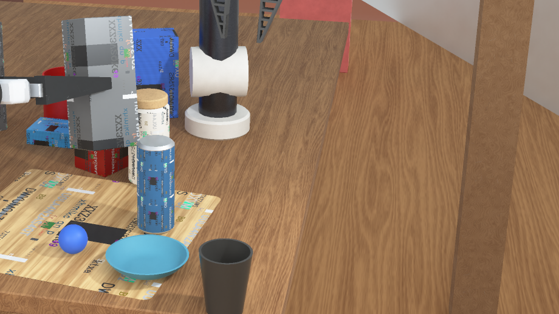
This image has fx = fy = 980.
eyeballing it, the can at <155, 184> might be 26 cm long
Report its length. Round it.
14 cm.
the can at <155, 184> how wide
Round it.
5 cm.
